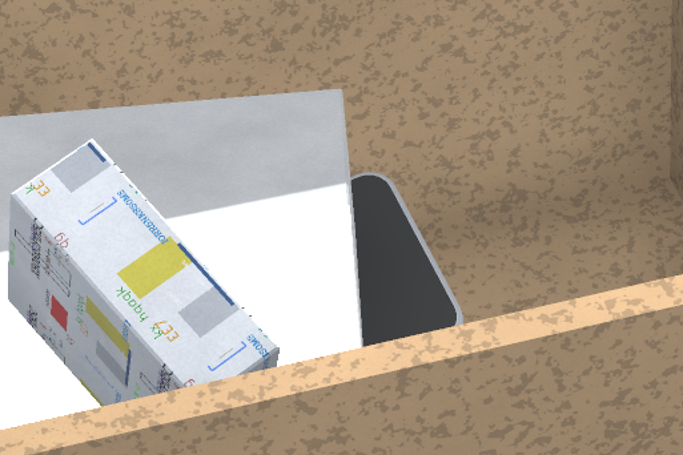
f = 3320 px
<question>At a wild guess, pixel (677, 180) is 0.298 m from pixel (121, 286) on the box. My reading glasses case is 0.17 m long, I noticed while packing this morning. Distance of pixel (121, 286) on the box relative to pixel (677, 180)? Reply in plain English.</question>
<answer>Pixel (121, 286) on the box and pixel (677, 180) are 0.396 m apart.</answer>
